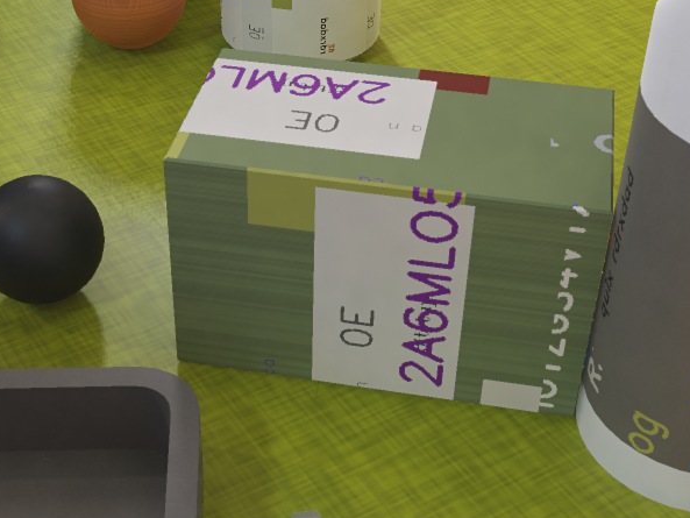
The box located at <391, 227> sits 35.5 cm from the camera.
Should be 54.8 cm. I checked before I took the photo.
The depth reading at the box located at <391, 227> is 54.8 cm.
